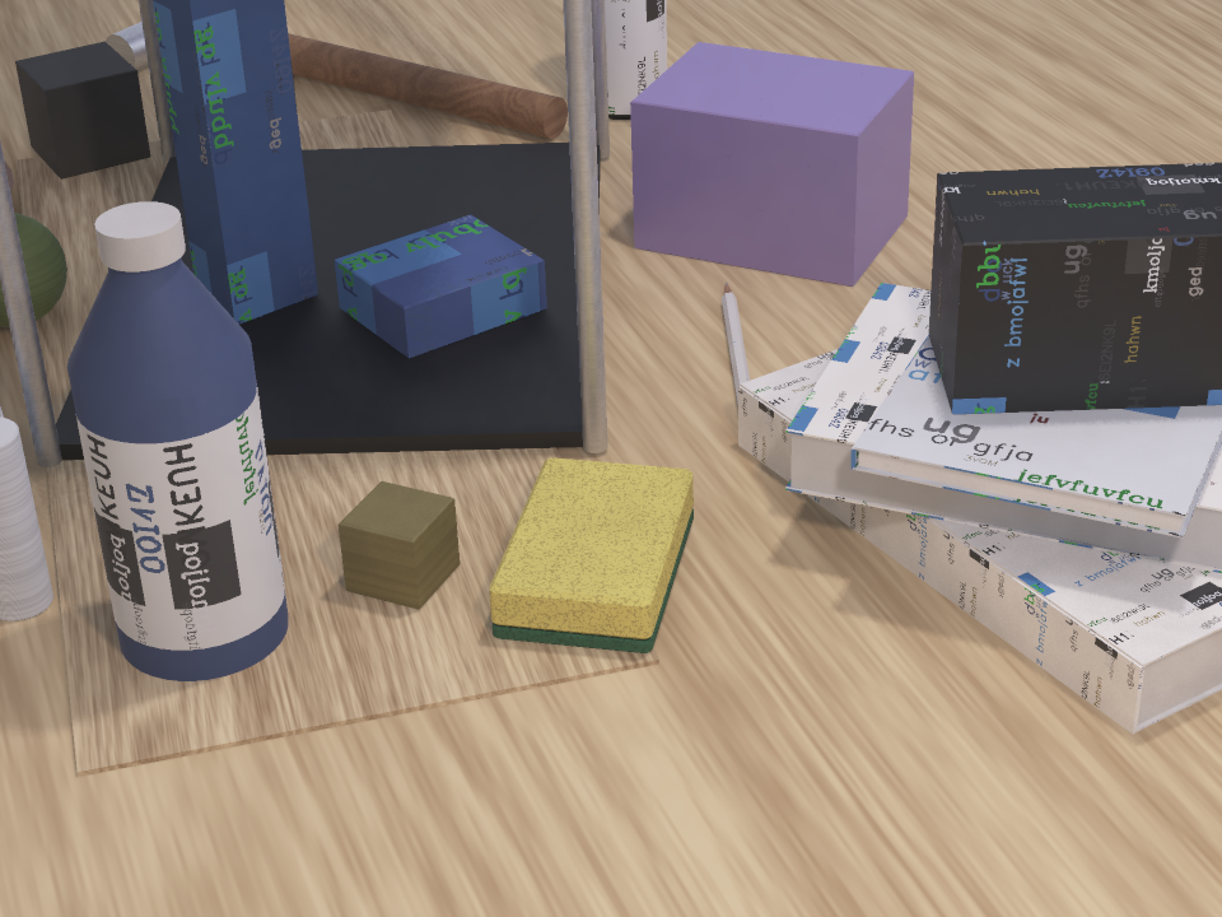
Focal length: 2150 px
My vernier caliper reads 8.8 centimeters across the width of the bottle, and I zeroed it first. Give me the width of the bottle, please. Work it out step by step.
Real span ≈ 8.8 cm (given)
So the width is 8.8 cm.
